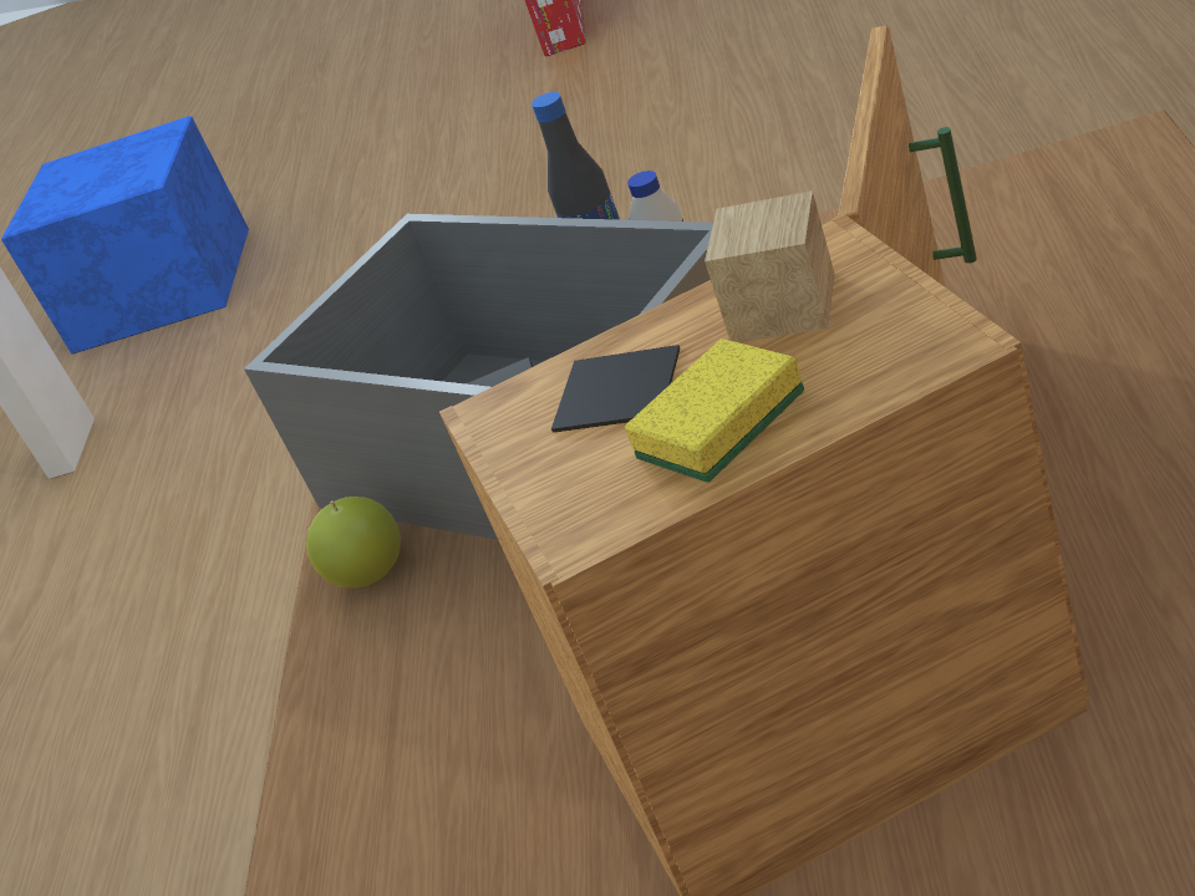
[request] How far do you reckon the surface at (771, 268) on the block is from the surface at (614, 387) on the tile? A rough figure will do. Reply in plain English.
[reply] approx 12 centimetres
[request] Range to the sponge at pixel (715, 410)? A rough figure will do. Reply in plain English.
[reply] Roughly 90 centimetres from the viewpoint.
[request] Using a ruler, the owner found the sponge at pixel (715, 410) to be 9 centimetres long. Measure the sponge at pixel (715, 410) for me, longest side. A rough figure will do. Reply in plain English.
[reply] It's 9 centimetres long.
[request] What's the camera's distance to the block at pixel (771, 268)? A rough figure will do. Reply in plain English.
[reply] That's 89 centimetres.
